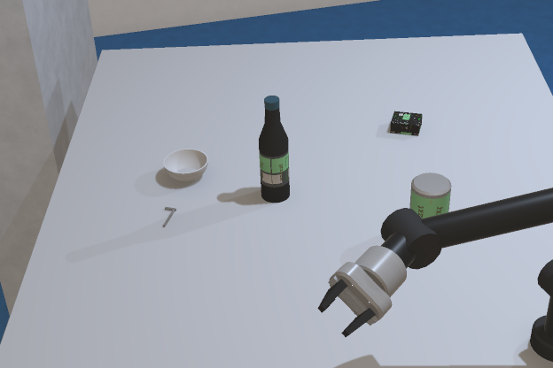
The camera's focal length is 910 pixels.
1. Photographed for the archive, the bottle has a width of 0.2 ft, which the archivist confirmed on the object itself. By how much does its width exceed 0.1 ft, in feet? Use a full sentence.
That comes to 0.1 ft.
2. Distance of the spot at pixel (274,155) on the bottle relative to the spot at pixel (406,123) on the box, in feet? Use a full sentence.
The spot at pixel (406,123) on the box and the spot at pixel (274,155) on the bottle are 1.4 ft apart.
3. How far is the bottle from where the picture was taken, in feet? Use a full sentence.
The camera sees the bottle at a depth of 6.3 ft.
